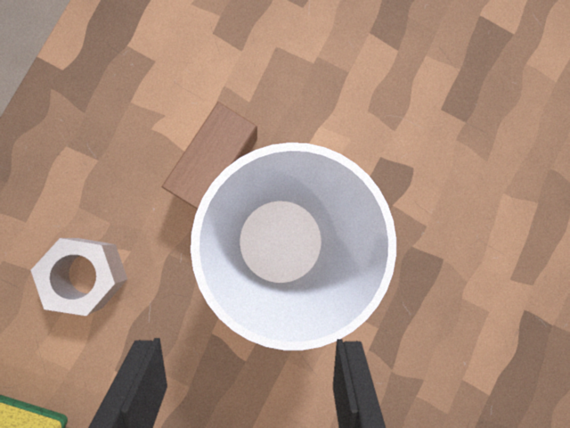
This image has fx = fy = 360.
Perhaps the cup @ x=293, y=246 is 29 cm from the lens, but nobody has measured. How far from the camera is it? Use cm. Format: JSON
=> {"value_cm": 22.1}
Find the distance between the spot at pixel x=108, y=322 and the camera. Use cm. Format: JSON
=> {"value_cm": 21.3}
